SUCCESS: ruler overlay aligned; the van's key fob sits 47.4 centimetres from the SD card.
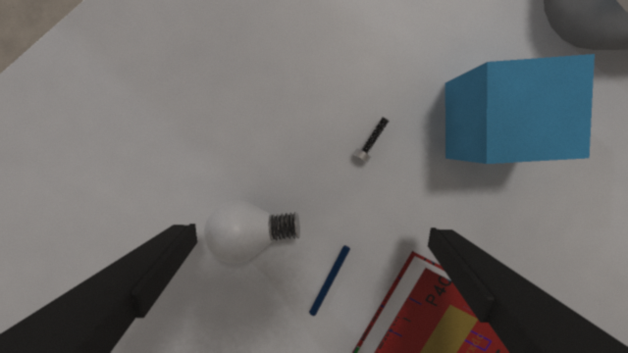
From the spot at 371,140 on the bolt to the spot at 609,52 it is 11 centimetres.
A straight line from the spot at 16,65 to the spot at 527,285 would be 22.5 centimetres long.
